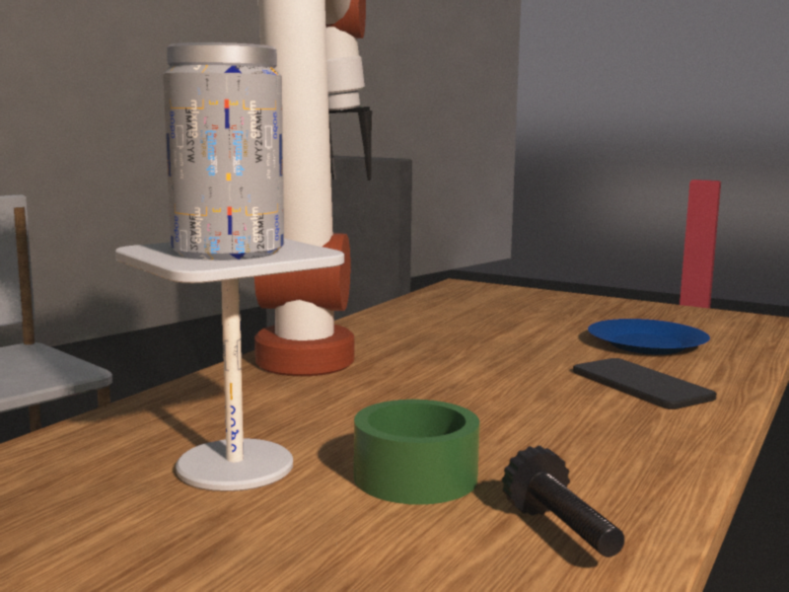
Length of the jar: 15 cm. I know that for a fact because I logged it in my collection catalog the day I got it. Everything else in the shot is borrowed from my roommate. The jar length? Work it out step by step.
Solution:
Actual span ≈ 15.0 cm (given)
No estimate is needed, so the answer is 15.0 cm.
